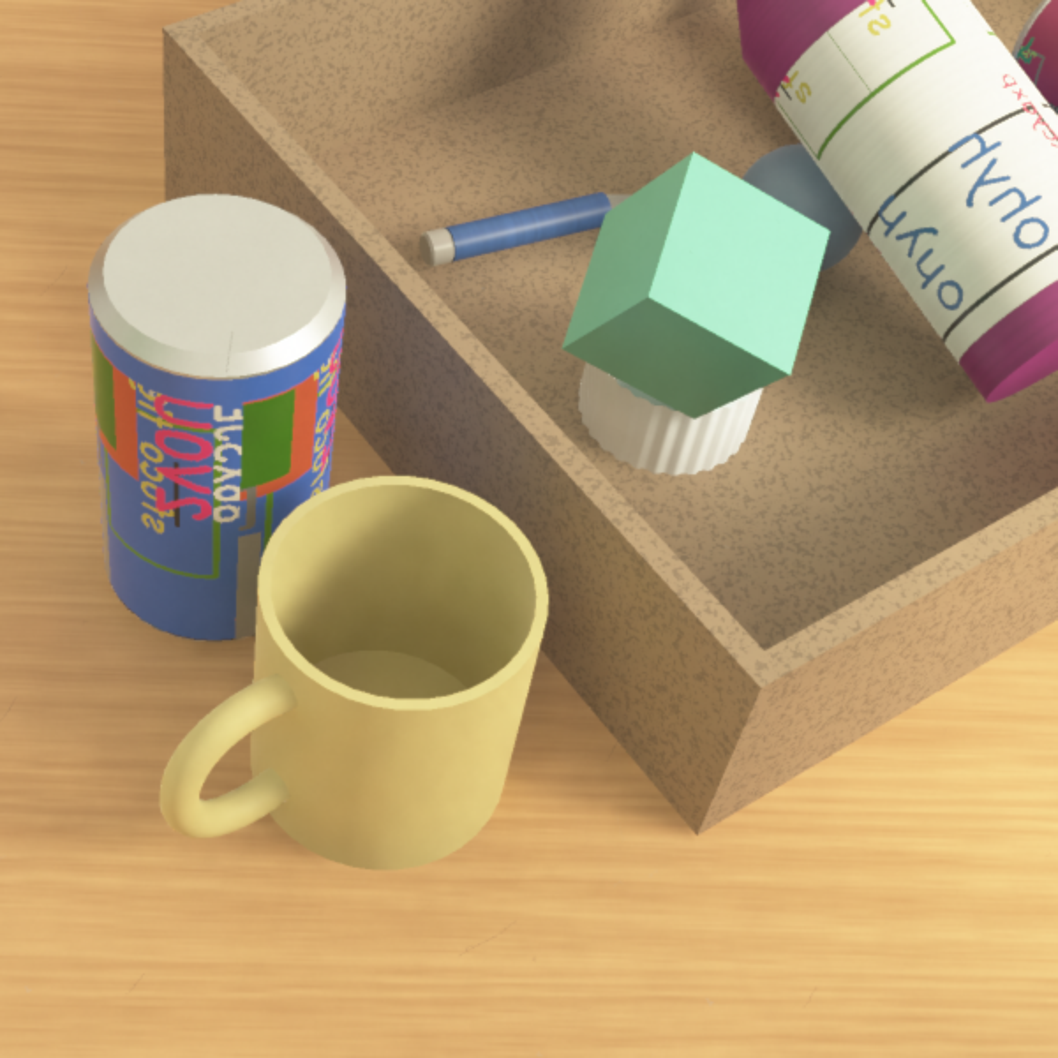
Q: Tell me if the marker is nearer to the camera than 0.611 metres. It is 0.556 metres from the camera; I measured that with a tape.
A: Yes.
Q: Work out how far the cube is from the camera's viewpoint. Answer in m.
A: 0.447 metres.
